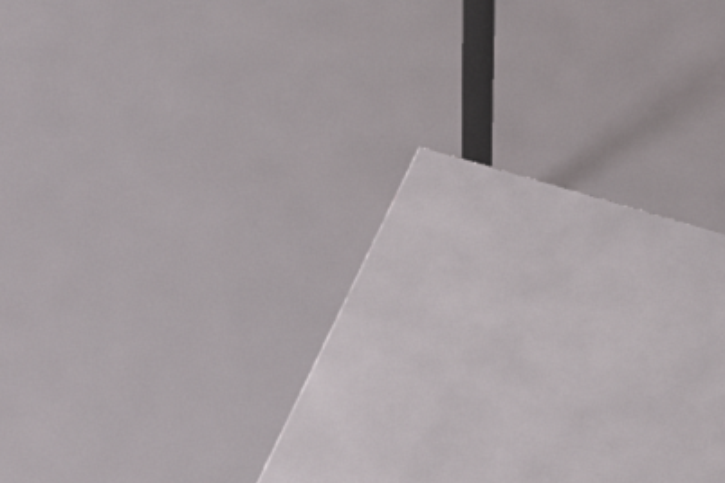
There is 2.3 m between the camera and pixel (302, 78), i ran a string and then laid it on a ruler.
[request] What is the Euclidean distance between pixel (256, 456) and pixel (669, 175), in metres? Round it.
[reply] I get 0.4 m.
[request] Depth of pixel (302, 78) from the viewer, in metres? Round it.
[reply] 2.3 m.
